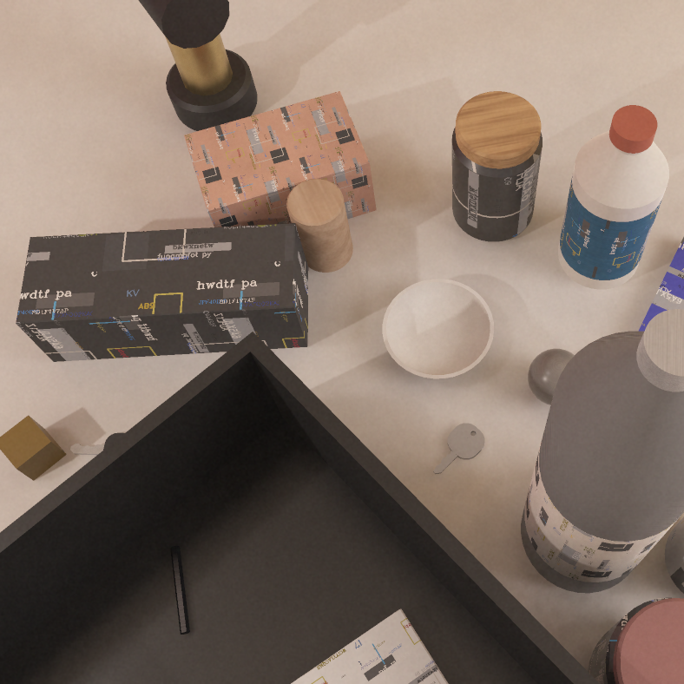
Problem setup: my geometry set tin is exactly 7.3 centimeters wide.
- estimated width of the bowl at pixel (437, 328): 8.5 centimeters
